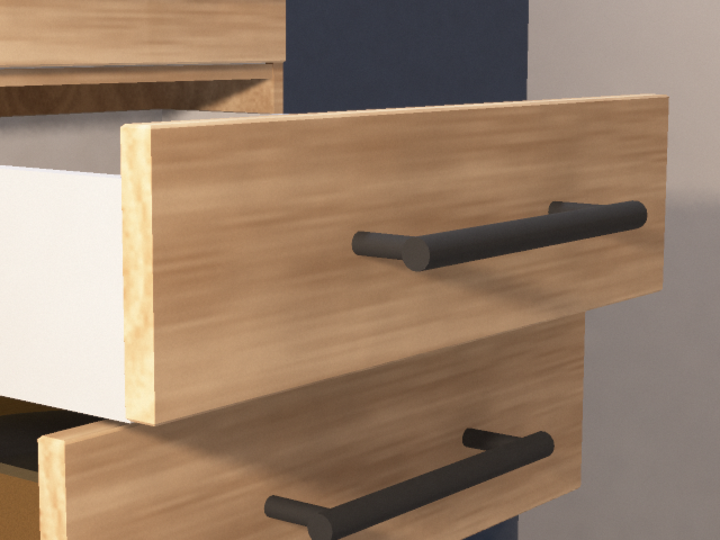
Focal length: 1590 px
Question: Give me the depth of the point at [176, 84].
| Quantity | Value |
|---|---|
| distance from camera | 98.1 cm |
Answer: 98.1 cm.

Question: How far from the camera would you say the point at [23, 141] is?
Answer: 88.6 cm.

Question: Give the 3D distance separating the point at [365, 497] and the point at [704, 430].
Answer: 72.4 cm.

